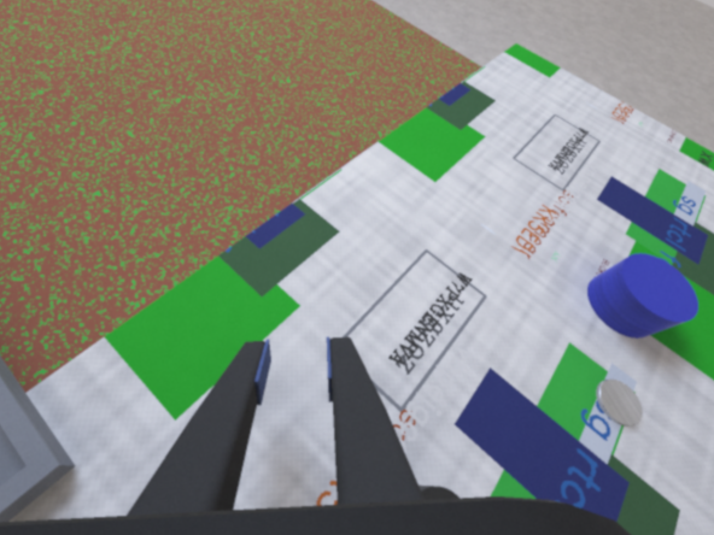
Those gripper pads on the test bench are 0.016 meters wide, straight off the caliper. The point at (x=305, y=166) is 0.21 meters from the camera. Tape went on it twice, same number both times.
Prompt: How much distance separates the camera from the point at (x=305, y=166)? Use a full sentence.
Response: Measured from the camera, the point at (x=305, y=166) is 0.21 meters away.

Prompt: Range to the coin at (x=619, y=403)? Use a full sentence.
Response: The camera depth at the coin at (x=619, y=403) is 0.17 meters.

